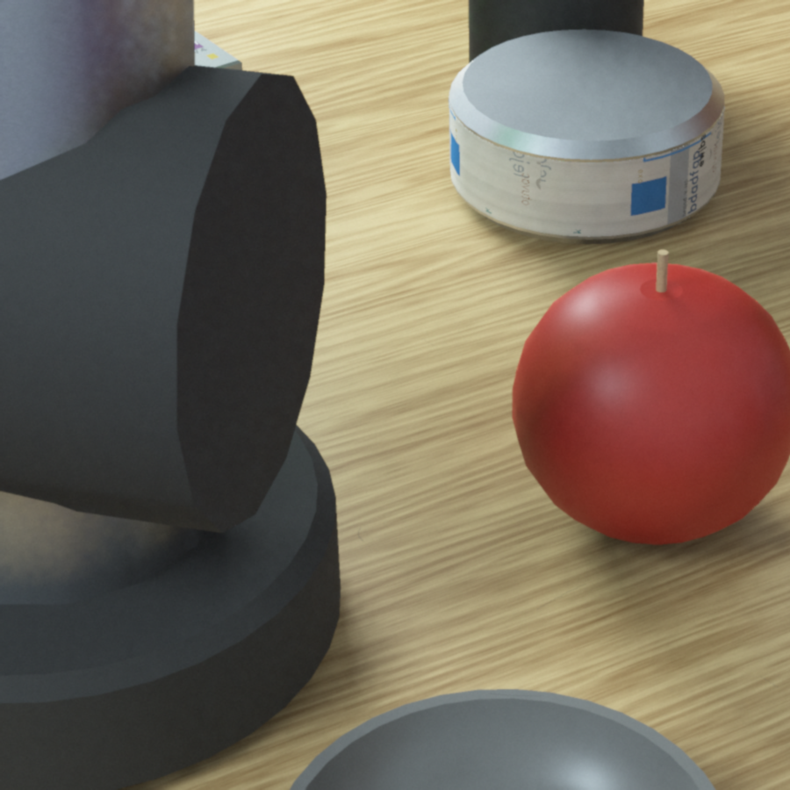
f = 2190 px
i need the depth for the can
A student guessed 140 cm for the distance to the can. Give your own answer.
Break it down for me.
Physical size ~ 8.3 cm
Opposite edges: (449, 136), (721, 136)
Apparent size = 721 - 449 = 272 px
Depth = focal length * physical size / apparent size = 2190 * 8.3 / 272 = 66.8 cm
